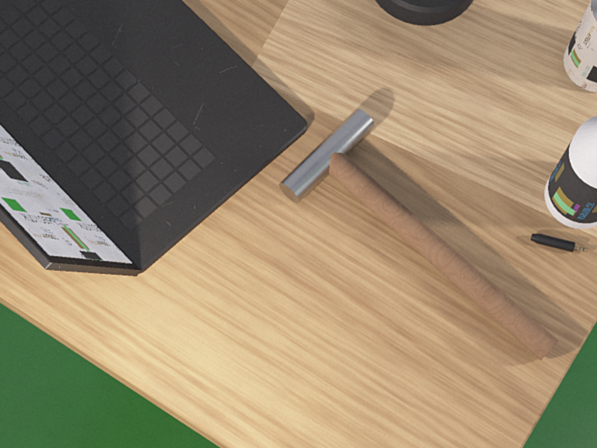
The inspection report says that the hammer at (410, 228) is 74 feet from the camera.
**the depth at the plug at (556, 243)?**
I'd estimate 4.4 feet.

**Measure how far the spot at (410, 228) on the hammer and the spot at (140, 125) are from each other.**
It's about 0.9 feet.

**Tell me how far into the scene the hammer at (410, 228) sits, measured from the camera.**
I think there's been a mix-up: it looks like 4.3 feet, not 74 feet.

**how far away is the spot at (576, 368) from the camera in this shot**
Its depth is about 7.2 feet.

